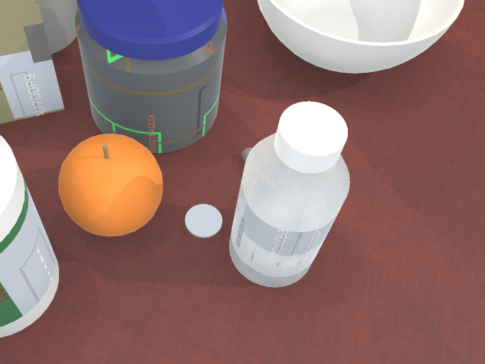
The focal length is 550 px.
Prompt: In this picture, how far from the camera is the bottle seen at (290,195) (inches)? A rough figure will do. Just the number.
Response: 10

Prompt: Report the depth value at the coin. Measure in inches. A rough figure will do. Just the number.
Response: 13

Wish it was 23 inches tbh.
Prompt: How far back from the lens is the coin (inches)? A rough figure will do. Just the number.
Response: 13

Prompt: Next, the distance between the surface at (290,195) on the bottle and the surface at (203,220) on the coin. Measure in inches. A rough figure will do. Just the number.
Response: 4

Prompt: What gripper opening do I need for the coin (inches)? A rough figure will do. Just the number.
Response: 1

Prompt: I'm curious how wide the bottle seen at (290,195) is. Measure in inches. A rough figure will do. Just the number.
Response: 2

